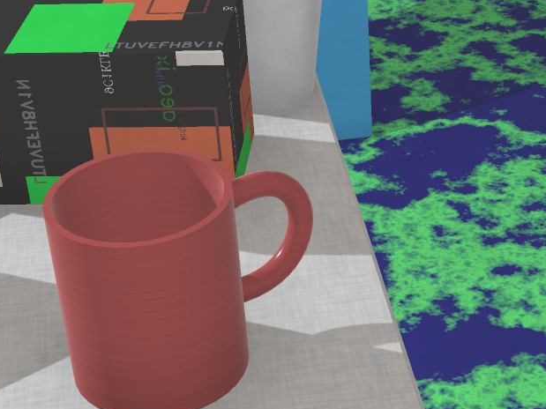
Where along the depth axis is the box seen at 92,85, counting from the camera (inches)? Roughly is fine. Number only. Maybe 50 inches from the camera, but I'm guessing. 23
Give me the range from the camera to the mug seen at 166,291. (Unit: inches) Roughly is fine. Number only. 18
